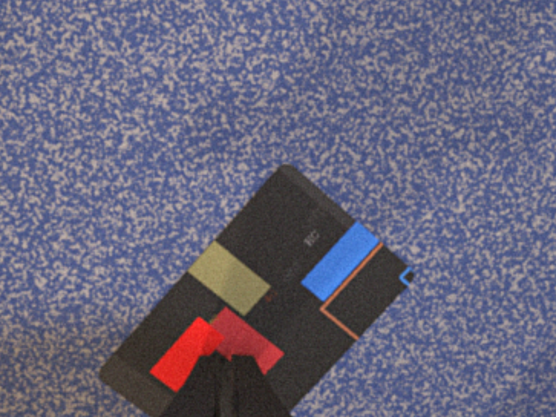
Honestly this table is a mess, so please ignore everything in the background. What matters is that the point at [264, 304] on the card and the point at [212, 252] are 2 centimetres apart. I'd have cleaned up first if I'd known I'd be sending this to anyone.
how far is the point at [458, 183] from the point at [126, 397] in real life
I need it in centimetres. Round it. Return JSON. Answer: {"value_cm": 10}
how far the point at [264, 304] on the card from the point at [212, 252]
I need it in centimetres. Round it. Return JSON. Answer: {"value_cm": 2}
